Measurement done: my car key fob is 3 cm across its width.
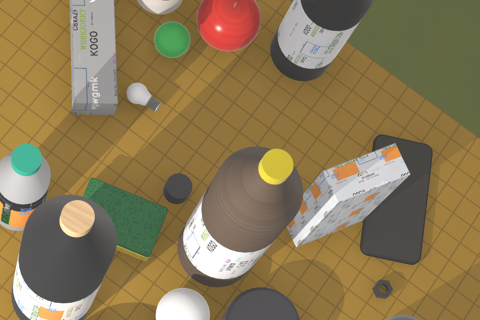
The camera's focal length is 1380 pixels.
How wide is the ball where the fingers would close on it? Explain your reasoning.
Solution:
Distance from the camera ≈ 159.6 cm
Edges: (153, 39), (190, 39)
Size in pixels = 190 − 153 = 37 px
Actual size = distance from the camera × size in pixels / focal length = 159.6 × 37 / 1380 = 4.3 cm
